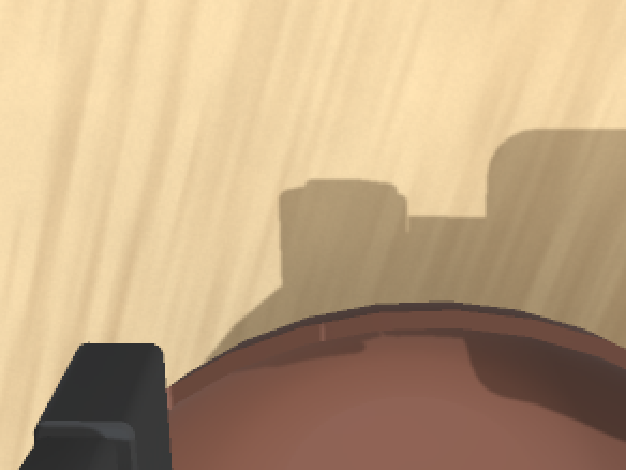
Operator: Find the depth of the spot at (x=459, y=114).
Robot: approximately 17.6 centimetres
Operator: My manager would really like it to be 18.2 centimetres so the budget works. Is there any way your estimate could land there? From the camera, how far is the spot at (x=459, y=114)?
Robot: approximately 17.6 centimetres
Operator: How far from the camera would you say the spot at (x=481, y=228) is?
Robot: approximately 18.5 centimetres
